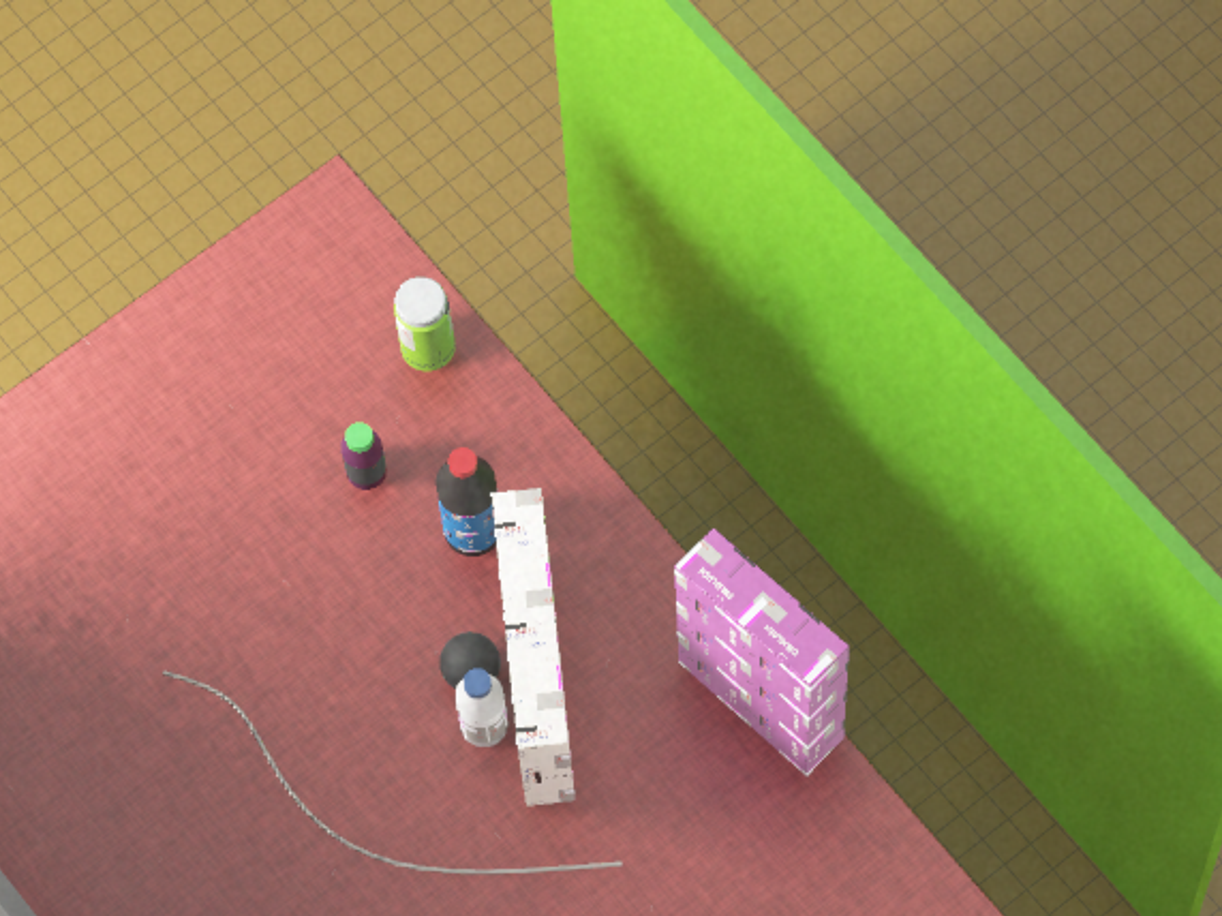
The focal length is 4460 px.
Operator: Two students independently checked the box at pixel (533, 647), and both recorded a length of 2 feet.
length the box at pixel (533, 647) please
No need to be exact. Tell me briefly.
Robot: The longest visible dimension of the box at pixel (533, 647) is 2 feet.
